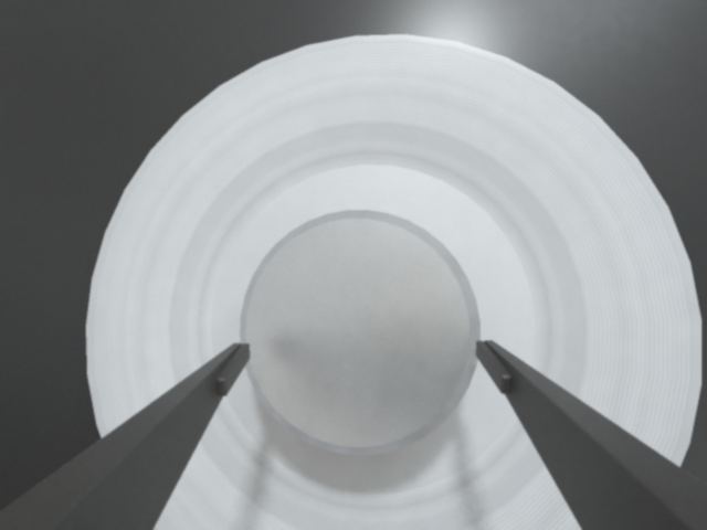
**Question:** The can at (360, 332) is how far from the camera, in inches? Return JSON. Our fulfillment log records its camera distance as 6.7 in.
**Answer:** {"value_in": 6.7}

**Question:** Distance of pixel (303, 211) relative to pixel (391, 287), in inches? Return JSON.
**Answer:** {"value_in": 3.2}

